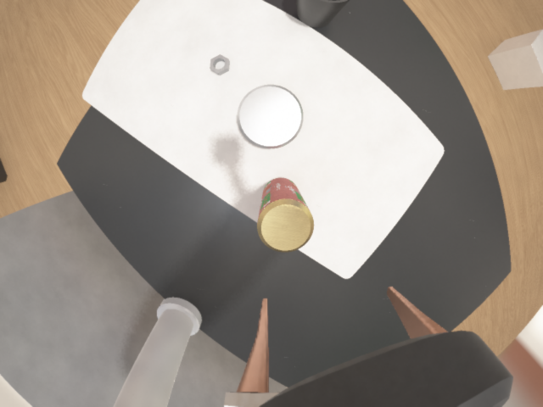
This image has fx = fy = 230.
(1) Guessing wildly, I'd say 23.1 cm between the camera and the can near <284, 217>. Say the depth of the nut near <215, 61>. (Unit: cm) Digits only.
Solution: 28
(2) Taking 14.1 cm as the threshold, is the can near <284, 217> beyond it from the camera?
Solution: Yes
